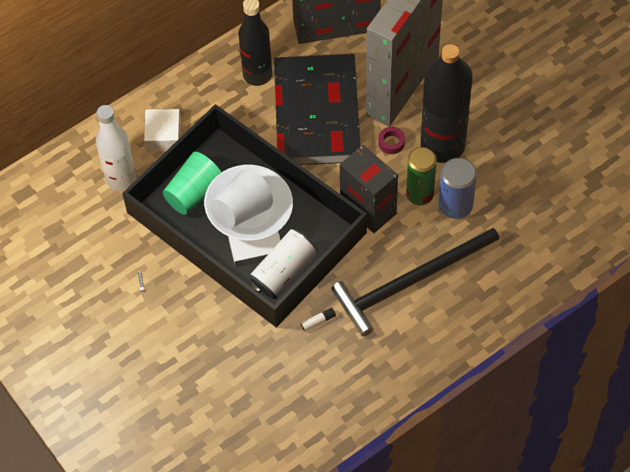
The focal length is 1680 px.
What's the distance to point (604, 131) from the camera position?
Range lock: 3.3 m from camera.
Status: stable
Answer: No need to estimate: it's 3.3 m.
